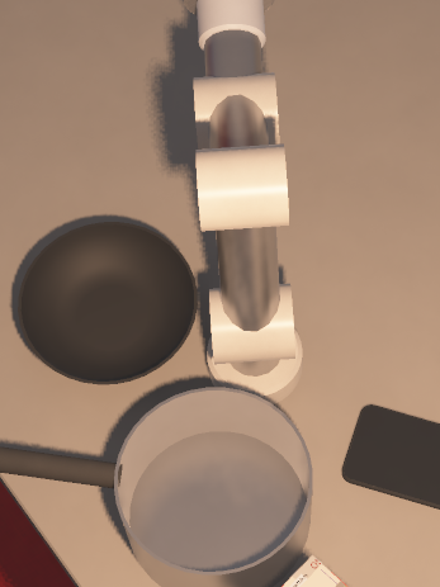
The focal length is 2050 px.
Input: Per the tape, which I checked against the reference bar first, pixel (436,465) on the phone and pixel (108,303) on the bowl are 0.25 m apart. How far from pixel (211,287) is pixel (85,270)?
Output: Roughly 0.09 m.
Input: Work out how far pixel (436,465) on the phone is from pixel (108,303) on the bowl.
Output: 0.25 m.
